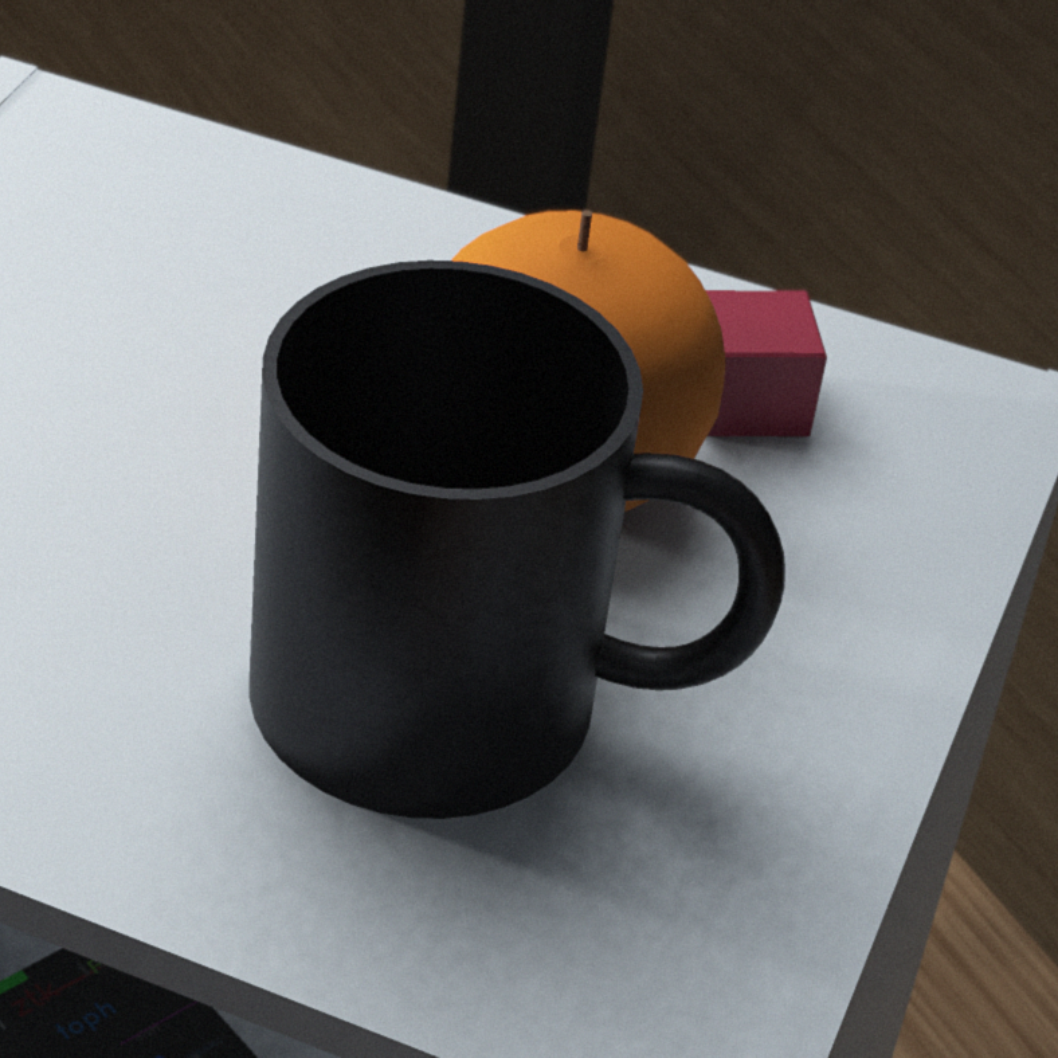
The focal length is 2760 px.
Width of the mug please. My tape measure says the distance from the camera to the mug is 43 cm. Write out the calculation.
Depth ≈ 43.0 cm (your figure)
Edge pixels: (255, 532), (783, 554)
Span in pixels = sqrt((783 - 255)^2 + (554 - 532)^2) = 528 px
Actual span = depth * span in pixels / focal length = 43.0 * 528 / 2760 = 8.2 cm
